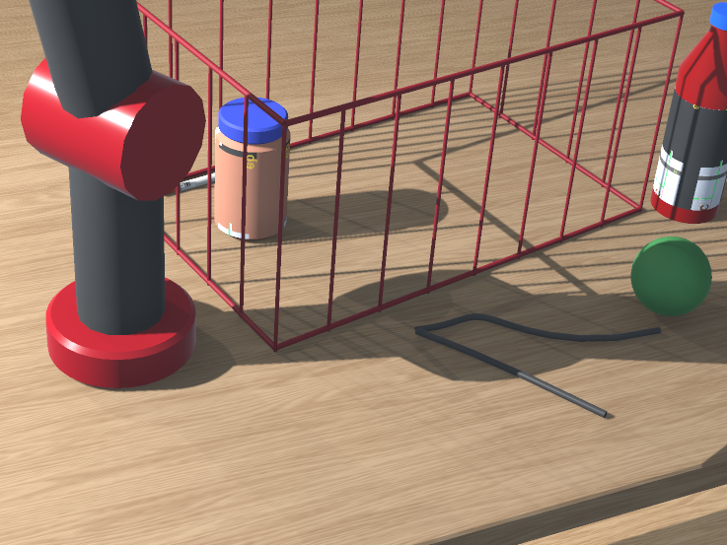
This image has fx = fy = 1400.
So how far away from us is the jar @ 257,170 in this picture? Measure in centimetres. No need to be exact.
117
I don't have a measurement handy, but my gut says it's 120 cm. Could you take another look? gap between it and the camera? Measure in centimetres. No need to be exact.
117
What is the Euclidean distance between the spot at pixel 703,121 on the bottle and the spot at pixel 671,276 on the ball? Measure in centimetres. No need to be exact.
18
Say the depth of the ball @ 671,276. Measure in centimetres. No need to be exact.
113
